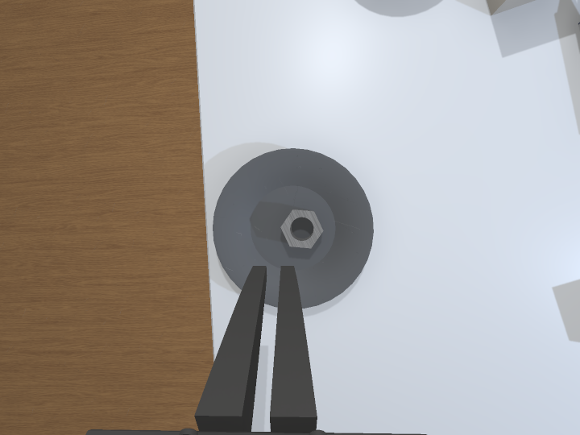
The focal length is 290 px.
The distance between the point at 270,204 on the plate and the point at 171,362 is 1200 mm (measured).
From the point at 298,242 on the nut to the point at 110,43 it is 1364 mm.
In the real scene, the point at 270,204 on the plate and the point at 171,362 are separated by 1200 mm, point to point.
